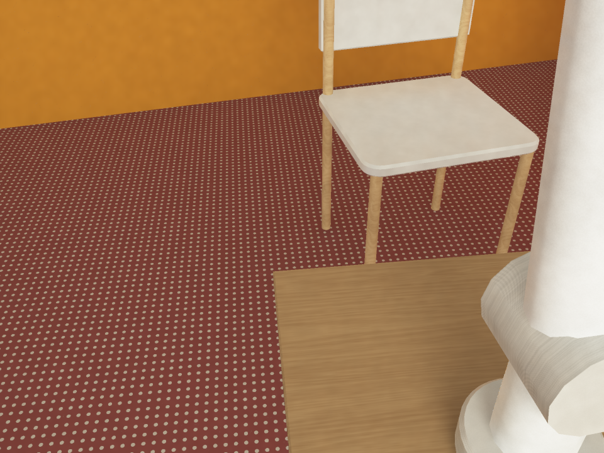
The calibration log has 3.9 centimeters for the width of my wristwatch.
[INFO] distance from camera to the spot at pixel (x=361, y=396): 58.4 centimeters
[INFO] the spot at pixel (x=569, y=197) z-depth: 32.4 centimeters
